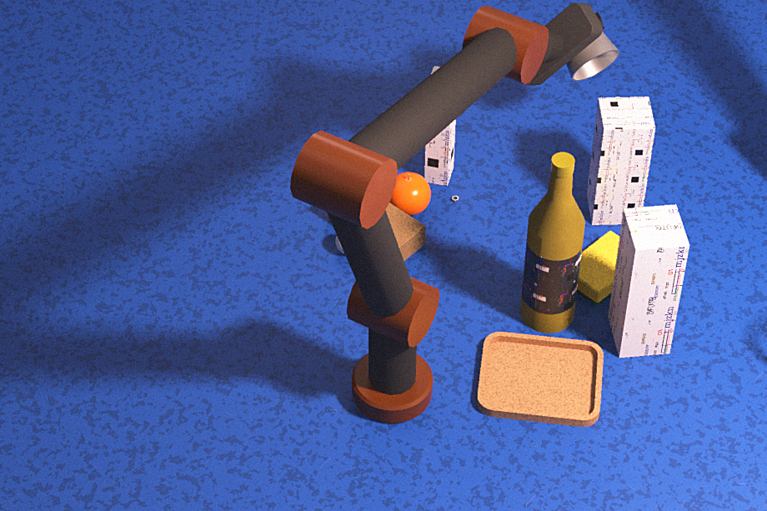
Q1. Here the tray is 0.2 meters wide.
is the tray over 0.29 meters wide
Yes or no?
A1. No

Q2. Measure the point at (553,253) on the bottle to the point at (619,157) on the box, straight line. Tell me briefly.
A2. Straight line: 0.29 meters.

